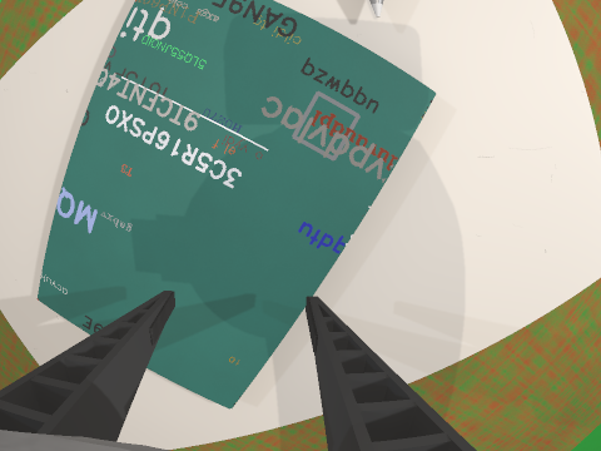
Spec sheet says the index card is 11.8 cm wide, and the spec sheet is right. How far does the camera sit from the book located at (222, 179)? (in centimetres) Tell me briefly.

Around 13.8 cm.

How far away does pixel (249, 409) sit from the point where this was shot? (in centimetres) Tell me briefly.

Estimated at 18.6 cm.

